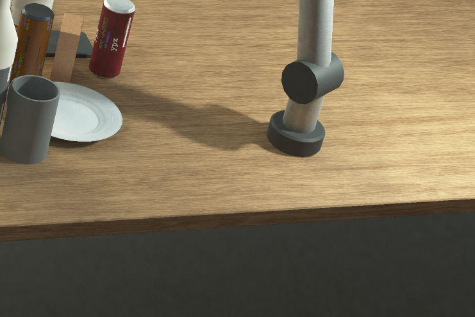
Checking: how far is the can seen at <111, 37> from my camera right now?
2.98 meters
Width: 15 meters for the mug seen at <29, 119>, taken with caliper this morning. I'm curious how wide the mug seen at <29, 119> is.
It looks closer to 0.07 meters, so I'd double-check that 15 meters.
